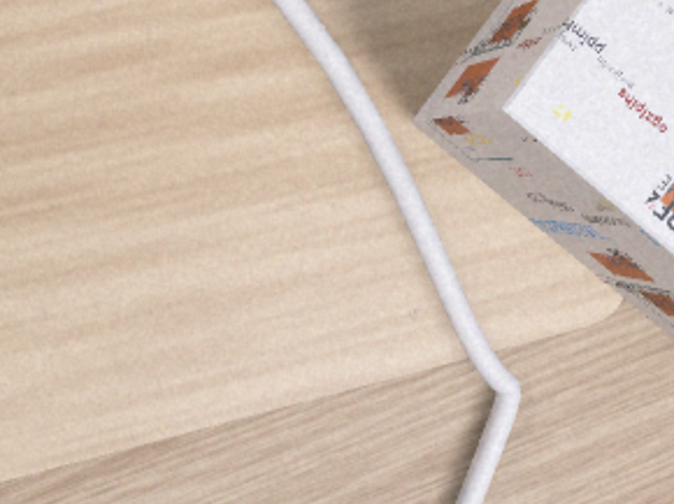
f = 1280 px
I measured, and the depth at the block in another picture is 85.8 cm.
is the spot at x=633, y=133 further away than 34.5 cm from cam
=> No.
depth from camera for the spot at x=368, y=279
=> Roughly 32.1 cm.
